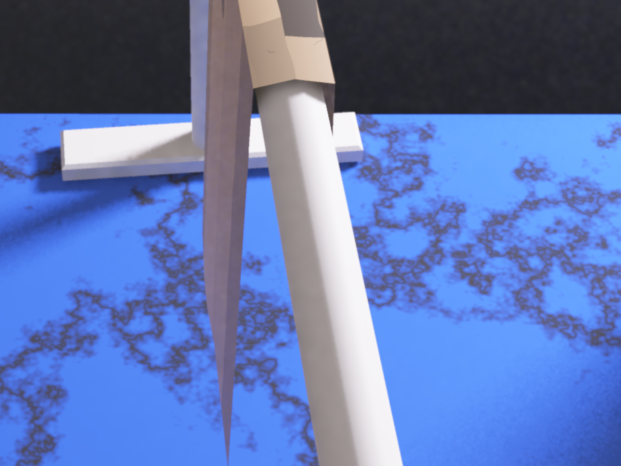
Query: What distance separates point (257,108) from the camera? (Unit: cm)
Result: About 112 centimeters from the camera.
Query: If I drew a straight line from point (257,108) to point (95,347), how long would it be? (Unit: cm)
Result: Somewhere around 37 centimeters.
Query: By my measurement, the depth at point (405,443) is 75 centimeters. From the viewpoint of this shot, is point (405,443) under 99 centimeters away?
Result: Yep.
